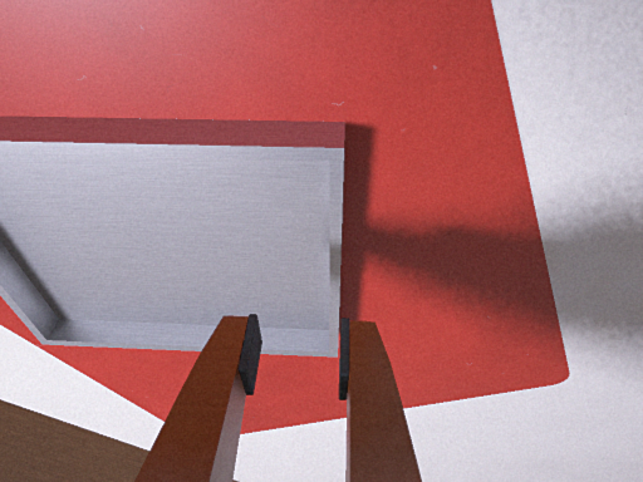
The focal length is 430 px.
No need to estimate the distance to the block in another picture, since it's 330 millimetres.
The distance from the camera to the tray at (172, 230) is 167 millimetres.
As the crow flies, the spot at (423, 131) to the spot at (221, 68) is 64 millimetres.
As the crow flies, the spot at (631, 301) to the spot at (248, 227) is 169 millimetres.
